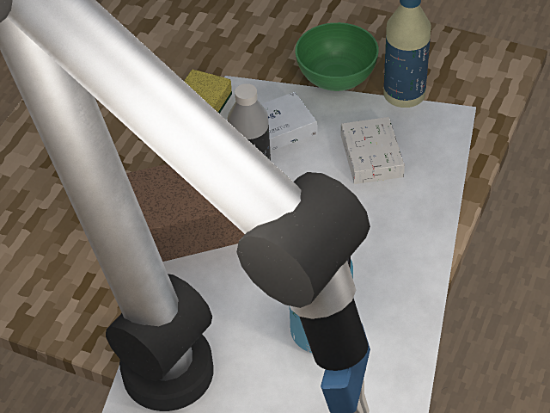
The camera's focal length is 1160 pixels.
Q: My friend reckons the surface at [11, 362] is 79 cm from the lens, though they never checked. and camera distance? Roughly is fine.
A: 249 cm.
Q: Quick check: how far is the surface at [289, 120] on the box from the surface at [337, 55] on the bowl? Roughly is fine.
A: 18 cm.
